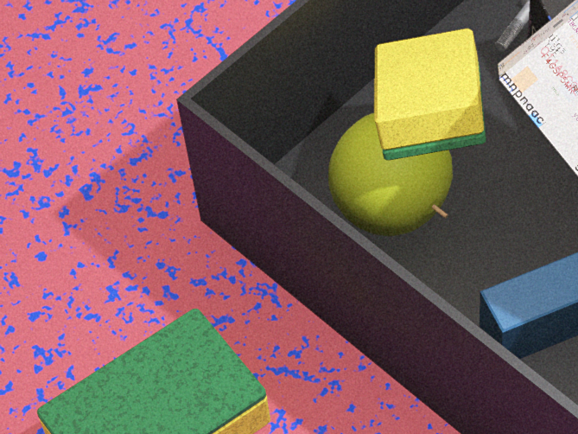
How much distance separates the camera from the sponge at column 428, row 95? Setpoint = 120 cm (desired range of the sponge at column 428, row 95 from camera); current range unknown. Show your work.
Physical size ≈ 5.8 cm
Edge pixels: (375, 103), (481, 85)
Size in pixels = sqrt((481 - 375)^2 + (103 - 85)^2) = 108 px
Focal length ≈ 2000 px
Distance = focal length * physical size / size in pixels = 2000 * 5.8 / 108 = 107.4 cm
